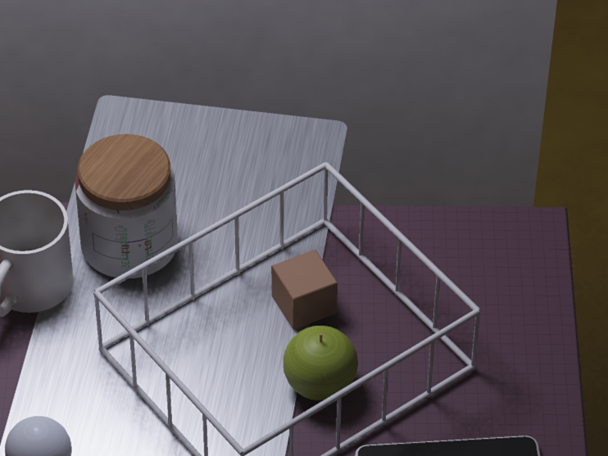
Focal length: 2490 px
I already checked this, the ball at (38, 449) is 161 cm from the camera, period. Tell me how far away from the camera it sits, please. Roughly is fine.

161 cm

